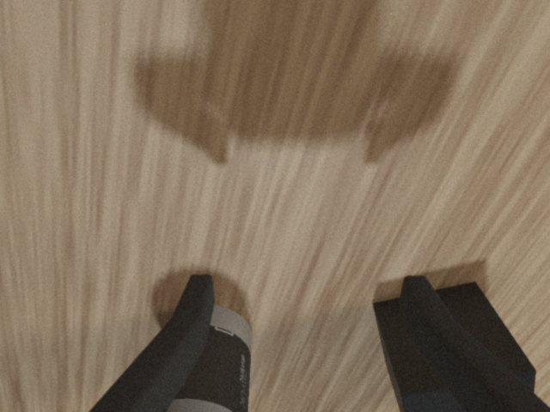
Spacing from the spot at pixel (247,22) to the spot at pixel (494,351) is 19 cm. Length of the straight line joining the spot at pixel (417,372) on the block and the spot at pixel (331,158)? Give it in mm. 114mm
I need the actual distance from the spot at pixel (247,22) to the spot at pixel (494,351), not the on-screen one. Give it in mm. 190mm
